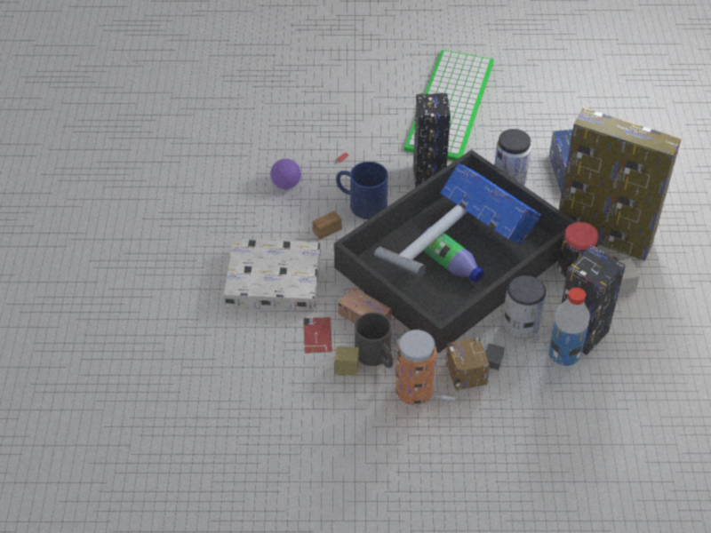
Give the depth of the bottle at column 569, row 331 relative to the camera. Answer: 2.22 m.
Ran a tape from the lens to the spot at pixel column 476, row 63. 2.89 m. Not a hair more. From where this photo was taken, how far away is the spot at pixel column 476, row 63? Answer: 2.89 m.
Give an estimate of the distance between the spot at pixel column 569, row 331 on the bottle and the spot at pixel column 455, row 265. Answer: 0.31 m.
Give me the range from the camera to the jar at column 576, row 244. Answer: 2.39 m.
